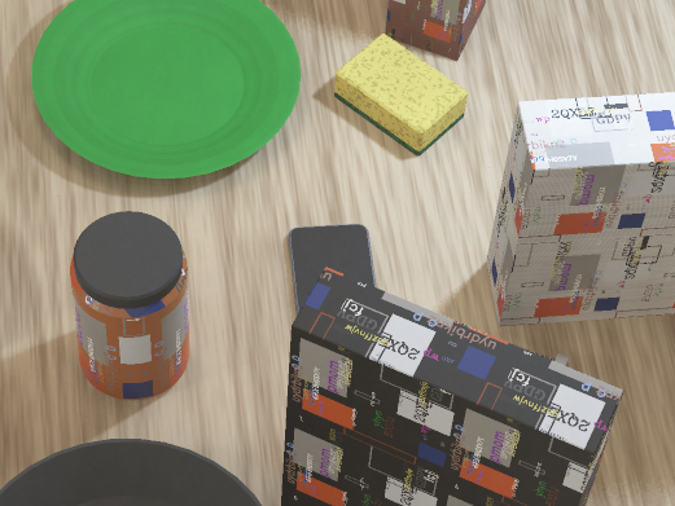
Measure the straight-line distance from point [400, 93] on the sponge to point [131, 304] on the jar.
Around 0.38 m.
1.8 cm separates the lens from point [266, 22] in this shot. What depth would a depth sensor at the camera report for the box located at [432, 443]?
Around 1.29 m.
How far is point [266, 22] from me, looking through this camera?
That 1.8 cm doesn't fit this picture. I'd estimate 1.78 m.
